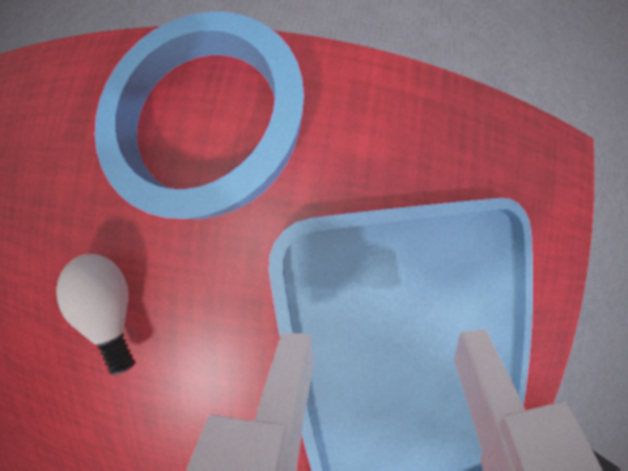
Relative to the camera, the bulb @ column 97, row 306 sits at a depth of 10.8 cm.
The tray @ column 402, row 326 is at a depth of 15 cm.
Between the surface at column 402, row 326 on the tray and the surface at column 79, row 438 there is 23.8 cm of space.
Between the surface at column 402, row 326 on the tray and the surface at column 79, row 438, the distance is 23.8 cm.
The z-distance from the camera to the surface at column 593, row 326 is 109.6 cm.
